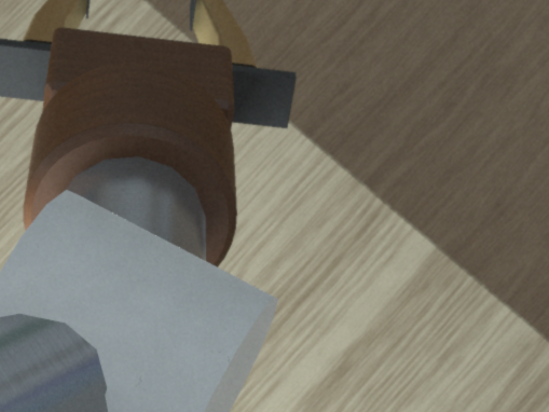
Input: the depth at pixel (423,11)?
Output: about 1.858 m
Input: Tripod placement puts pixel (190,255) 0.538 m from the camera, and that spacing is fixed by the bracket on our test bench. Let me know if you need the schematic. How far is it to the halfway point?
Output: 0.269 m
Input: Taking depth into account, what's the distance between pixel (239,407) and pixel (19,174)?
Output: about 0.194 m
